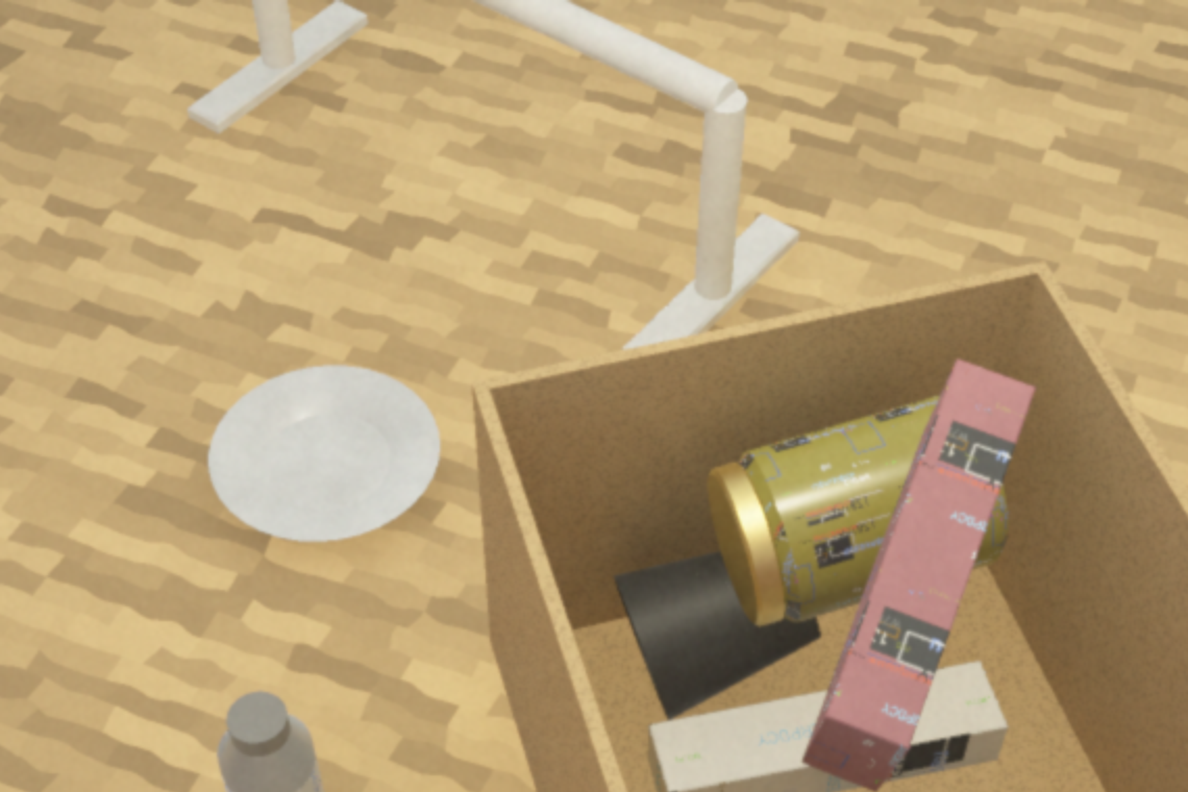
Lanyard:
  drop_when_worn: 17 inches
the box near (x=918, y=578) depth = 31.7 inches
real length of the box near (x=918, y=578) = 7.5 inches
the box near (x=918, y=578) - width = 1.5 inches
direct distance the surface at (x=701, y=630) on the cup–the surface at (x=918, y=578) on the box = 7.7 inches
